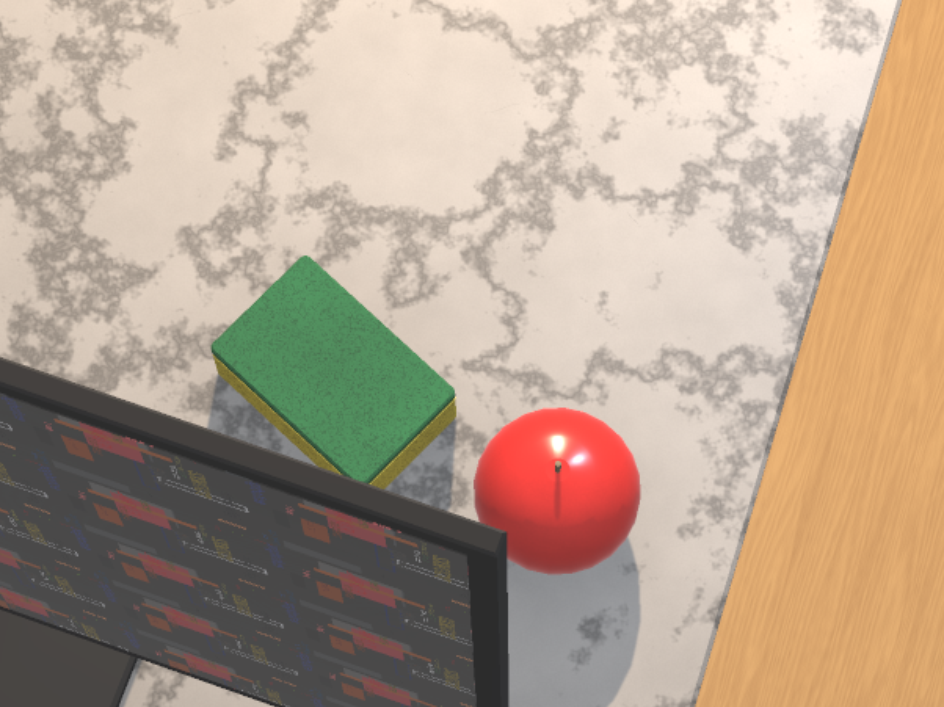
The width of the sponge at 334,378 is 6 cm.
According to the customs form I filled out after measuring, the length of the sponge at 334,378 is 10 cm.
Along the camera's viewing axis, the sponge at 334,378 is 144 cm out.
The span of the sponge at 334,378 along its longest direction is 10 cm.
